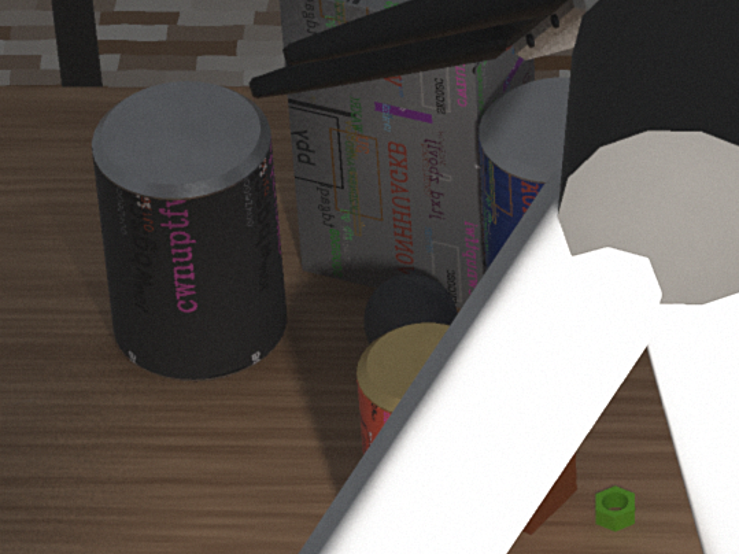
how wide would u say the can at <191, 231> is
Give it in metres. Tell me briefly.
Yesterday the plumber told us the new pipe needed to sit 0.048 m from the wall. That'd be about 0.07 m.
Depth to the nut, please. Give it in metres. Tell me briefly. Close to 2.22 m.
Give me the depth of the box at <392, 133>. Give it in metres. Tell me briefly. Roughly 2.26 m.
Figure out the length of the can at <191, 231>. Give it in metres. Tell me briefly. Somewhere around 0.13 m.
